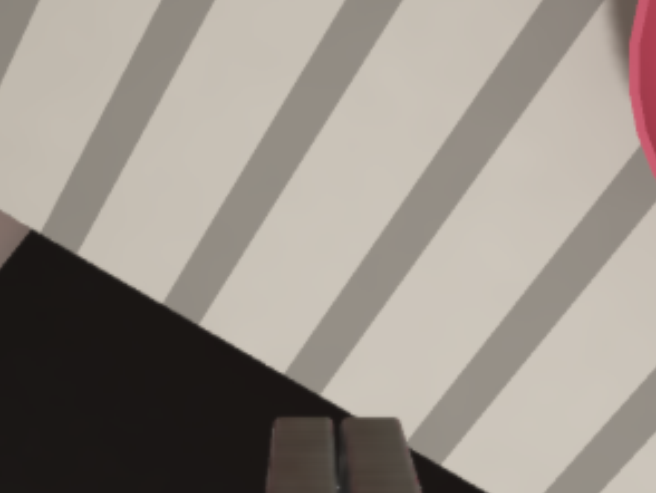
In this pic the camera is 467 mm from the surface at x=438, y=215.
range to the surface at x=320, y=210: 474 mm
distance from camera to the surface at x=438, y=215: 467 mm
